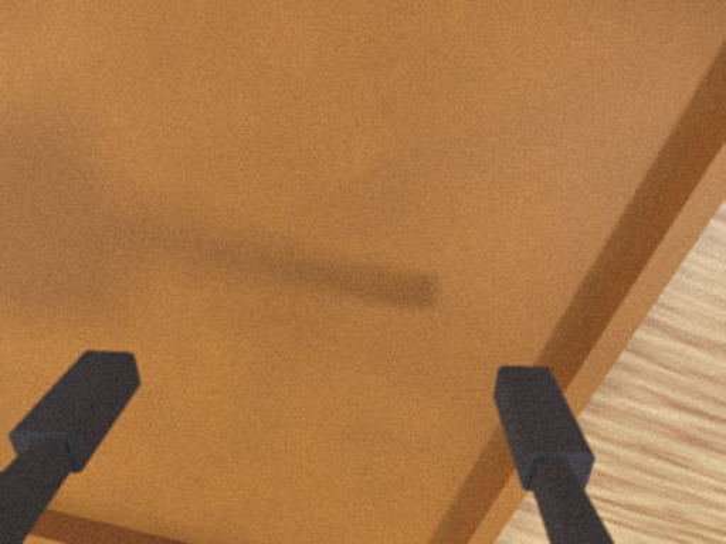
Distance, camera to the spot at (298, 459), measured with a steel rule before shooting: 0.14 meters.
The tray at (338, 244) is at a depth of 0.11 meters.
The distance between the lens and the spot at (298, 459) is 0.14 meters.
